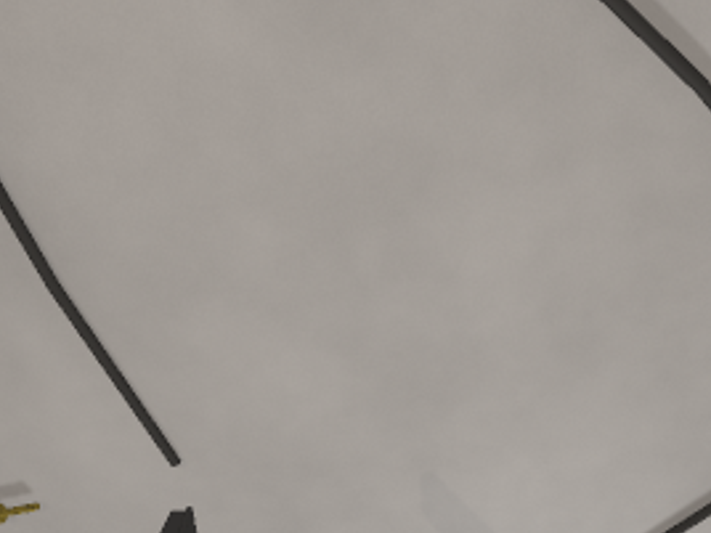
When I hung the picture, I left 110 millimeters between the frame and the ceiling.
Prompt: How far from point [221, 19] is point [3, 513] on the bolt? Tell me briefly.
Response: As the crow flies, point [3, 513] on the bolt to point [221, 19] is 183 millimeters.

